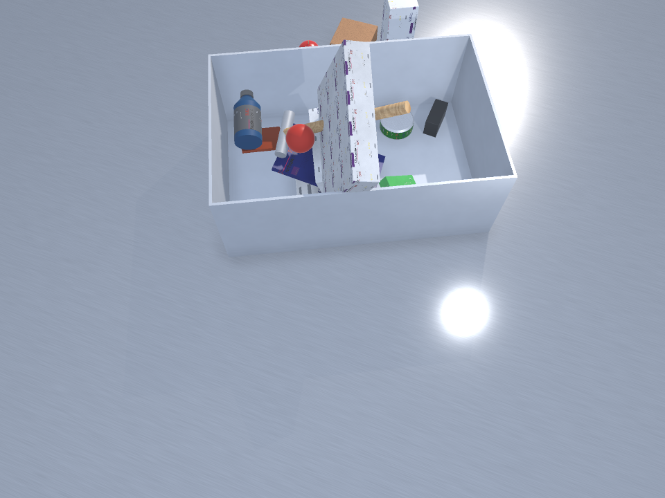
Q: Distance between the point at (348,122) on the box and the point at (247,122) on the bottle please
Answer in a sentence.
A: The direct distance between the point at (348,122) on the box and the point at (247,122) on the bottle works out to 29.8 cm.
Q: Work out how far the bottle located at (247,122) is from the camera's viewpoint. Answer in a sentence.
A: Seen from the camera, the bottle located at (247,122) lies at a depth of 119.8 cm.
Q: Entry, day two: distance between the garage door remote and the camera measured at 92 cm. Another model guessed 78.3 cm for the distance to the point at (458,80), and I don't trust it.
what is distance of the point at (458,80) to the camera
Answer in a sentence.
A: Seen from the camera, the point at (458,80) lies at a depth of 135.4 cm.
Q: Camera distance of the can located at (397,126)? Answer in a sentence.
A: The camera depth at the can located at (397,126) is 135 cm.
